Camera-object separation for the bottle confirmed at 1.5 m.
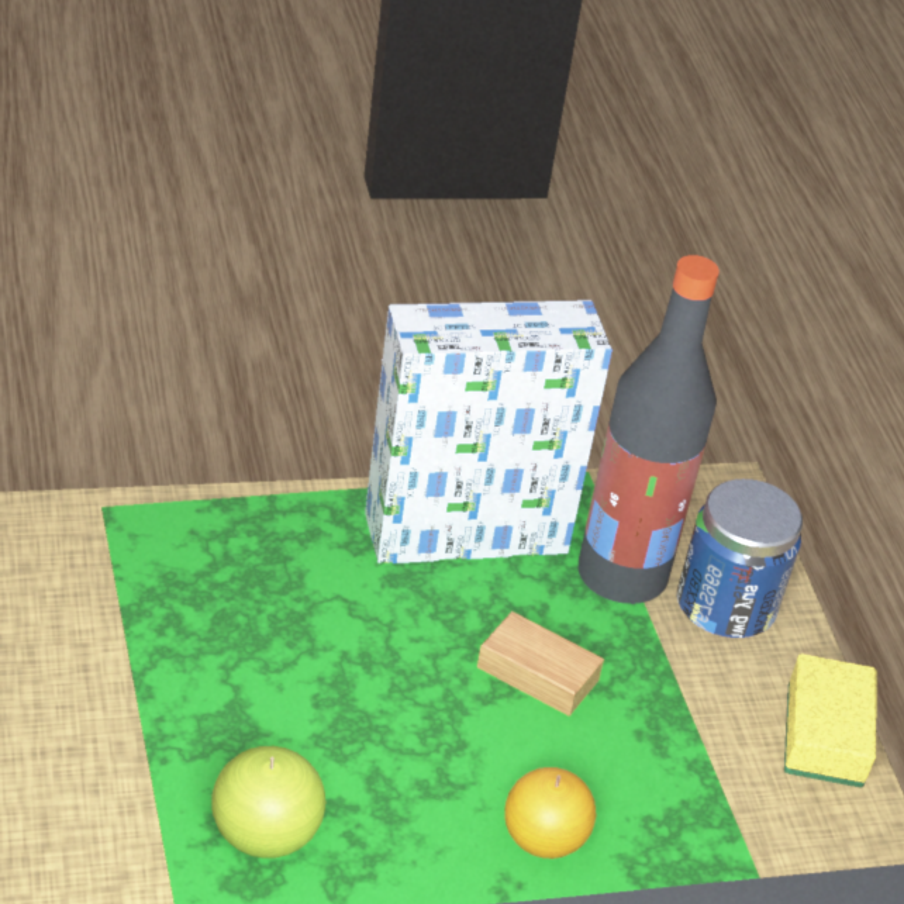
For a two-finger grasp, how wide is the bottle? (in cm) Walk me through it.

Depth = 150.0 cm (from the question)
Endpoints: (611, 416), (705, 441)
Apparent size = sqrt((705 - 611)^2 + (441 - 416)^2) = 97 px
Focal length: about 2000 px
Physical size = depth * apparent size / focal length = 150.0 * 97 / 2000 = 7.3 cm
